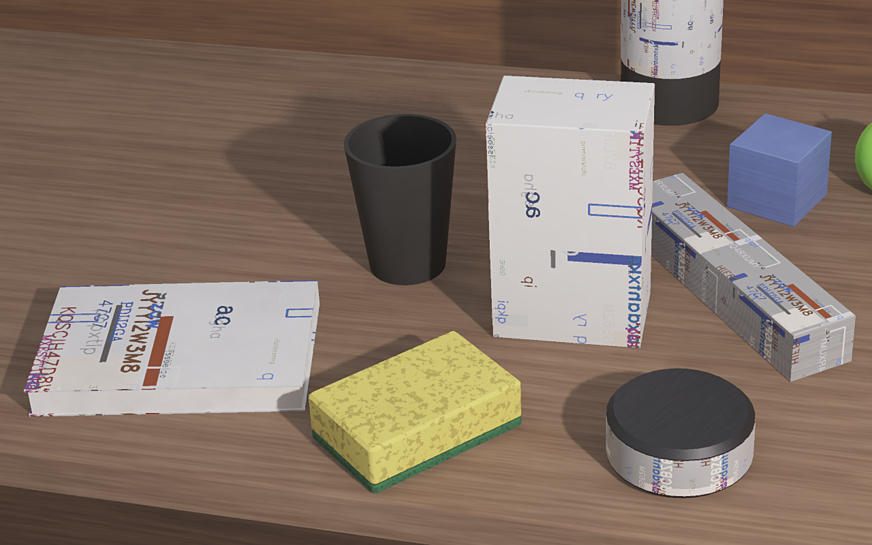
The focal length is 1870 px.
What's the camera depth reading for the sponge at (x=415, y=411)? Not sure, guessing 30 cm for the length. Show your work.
Real span ≈ 11.5 cm
Edge pixels: (327, 450), (503, 369)
Apparent span = sqrt((503 - 327)^2 + (450 - 369)^2) = 194 px
Depth = focal length * real span / apparent span = 1870 * 11.5 / 194 = 110.9 cm
